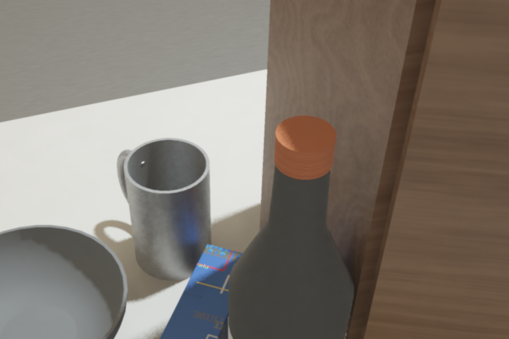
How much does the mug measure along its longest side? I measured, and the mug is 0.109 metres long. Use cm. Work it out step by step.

Actual size = 10.9 cm (from the question)
No estimate is needed, so the answer is 10.9 cm.
